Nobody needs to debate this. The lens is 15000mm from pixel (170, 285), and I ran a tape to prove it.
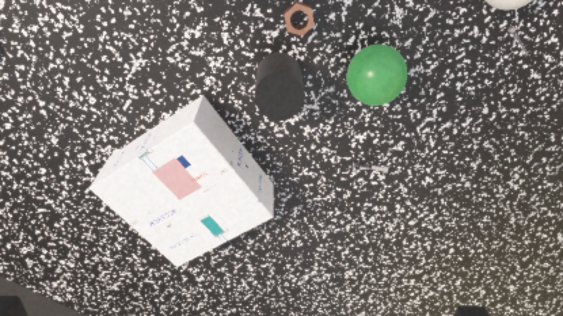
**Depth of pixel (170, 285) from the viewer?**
That 15000mm doesn't fit this picture. I'd estimate 438mm.

